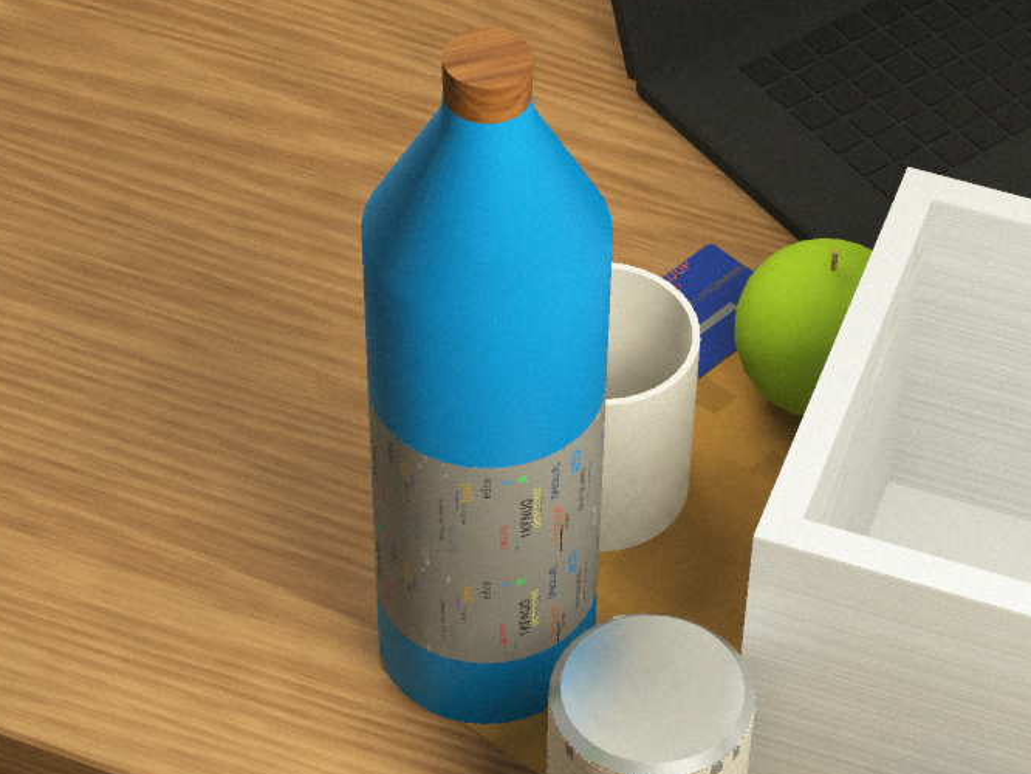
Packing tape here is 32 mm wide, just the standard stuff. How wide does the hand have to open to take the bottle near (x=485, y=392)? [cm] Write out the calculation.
Depth ≈ 108.7 cm
Opposite edges: (367, 376), (606, 376)
Size in pixels = 606 − 367 = 239 px
Focal length ≈ 3030 px
True size = depth × size in pixels / focal length = 108.7 × 239 / 3030 = 8.6 cm
